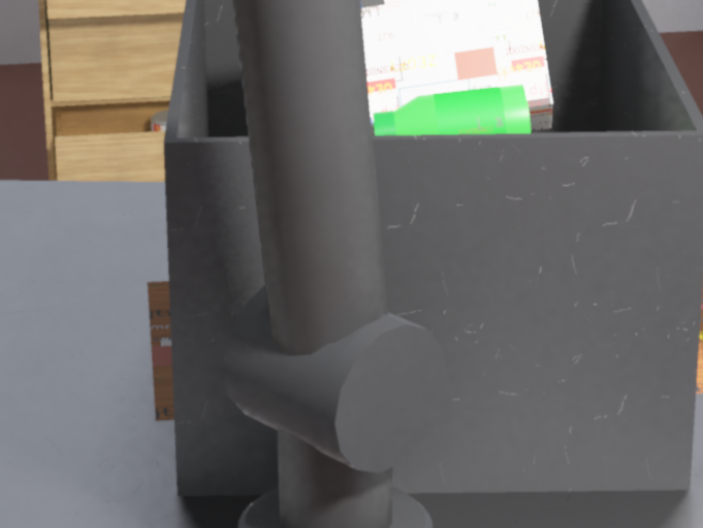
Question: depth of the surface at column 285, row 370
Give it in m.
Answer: 1.127 m.

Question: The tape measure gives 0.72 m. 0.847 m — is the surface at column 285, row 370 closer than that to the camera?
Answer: Yes.

